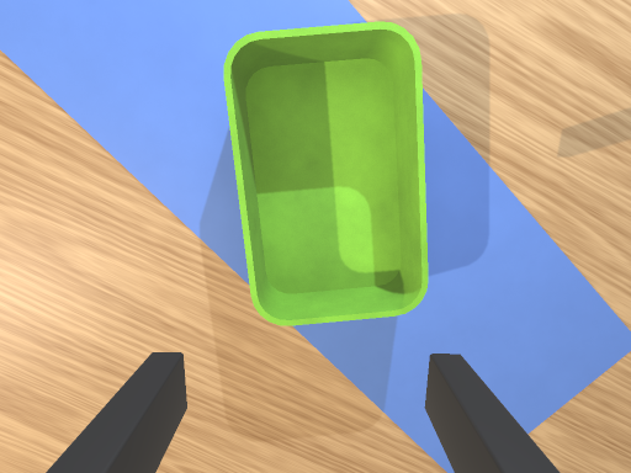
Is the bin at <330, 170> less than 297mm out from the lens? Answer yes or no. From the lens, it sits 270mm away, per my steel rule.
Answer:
Yes
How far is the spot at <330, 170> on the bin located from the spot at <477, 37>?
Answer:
145mm
